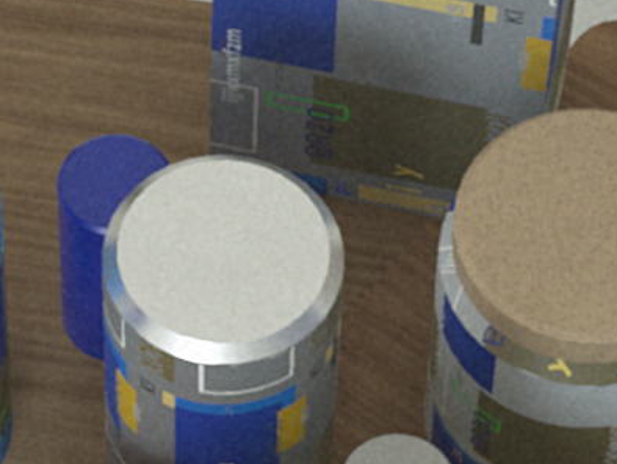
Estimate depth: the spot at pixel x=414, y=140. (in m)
approximately 1.52 m
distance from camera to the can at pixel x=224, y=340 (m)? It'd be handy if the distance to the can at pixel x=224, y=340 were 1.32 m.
approximately 1.4 m
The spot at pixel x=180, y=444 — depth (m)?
approximately 1.44 m
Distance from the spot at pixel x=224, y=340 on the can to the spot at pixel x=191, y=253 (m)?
approximately 0.03 m
